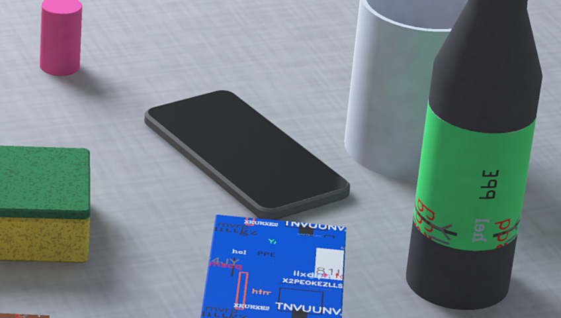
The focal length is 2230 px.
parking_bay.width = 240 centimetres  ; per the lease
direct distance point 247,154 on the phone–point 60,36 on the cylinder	16 centimetres.
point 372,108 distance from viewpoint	137 centimetres.
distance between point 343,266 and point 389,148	22 centimetres.
